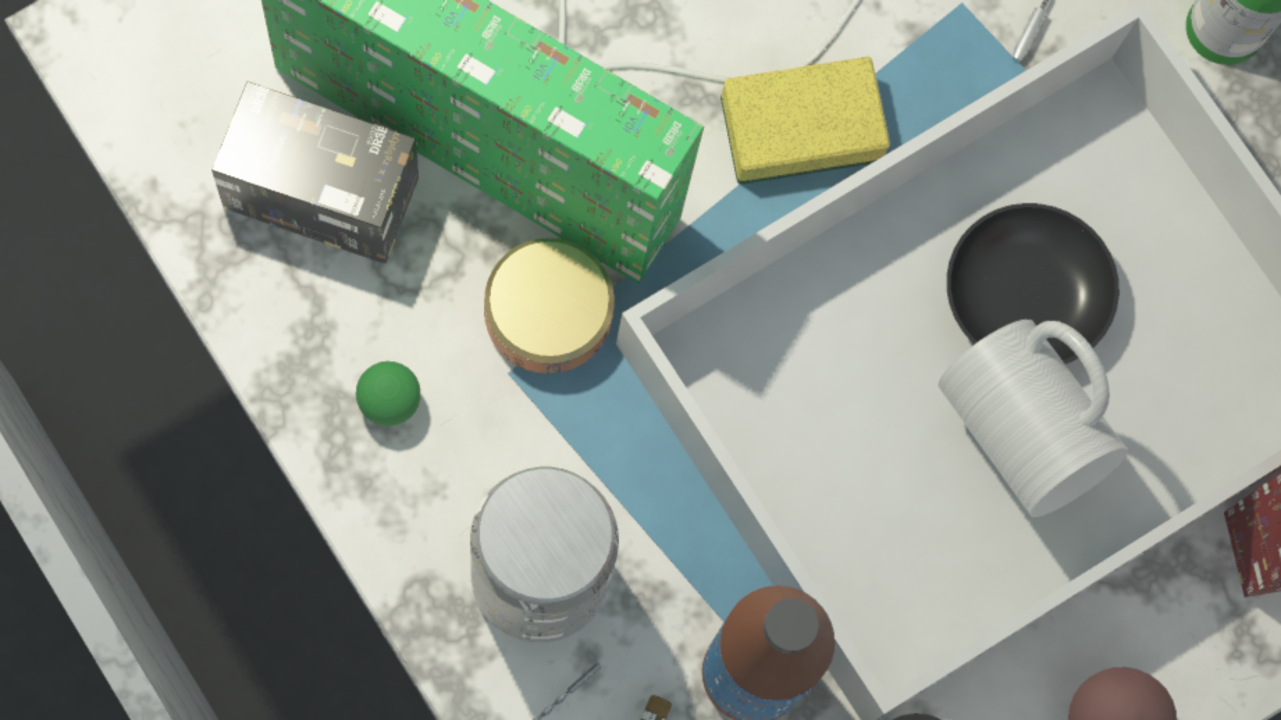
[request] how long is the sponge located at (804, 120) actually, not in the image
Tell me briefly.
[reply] I'd put the sponge located at (804, 120) at 0.1 m.
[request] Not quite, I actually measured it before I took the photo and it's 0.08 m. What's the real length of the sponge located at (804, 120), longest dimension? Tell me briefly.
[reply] 0.08 m, going by the figure you gave.
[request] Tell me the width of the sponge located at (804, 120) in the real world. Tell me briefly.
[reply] 0.05 m
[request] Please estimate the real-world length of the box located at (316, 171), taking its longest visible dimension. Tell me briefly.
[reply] 0.1 m.
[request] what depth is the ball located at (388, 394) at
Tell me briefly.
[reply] The depth is 1.27 m.
